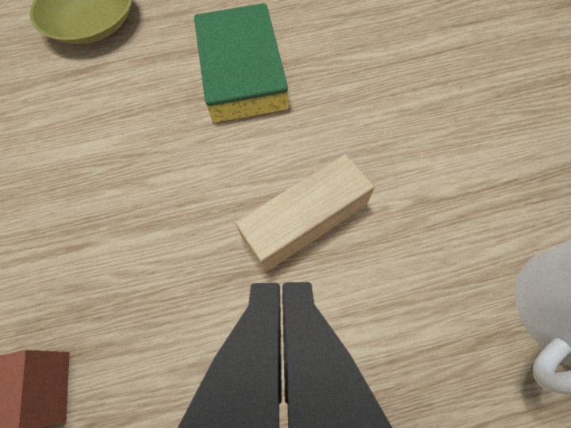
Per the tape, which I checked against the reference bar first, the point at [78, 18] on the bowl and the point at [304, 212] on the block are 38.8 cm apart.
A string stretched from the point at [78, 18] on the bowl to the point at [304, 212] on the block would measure 38.8 cm.
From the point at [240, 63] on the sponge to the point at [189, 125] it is 8.2 cm.
